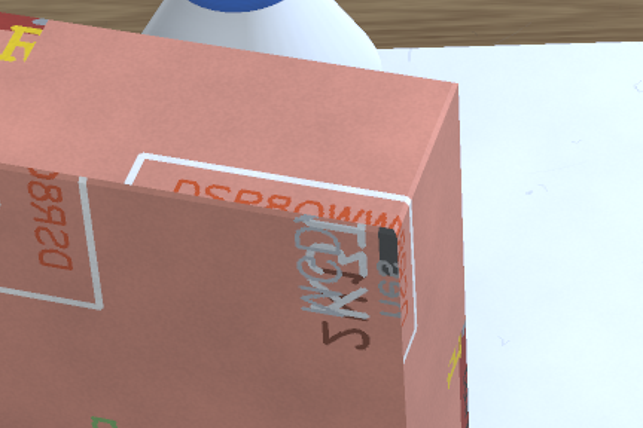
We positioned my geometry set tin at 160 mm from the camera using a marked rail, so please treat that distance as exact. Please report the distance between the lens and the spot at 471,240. 809 mm.
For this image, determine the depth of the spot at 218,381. 590 mm.
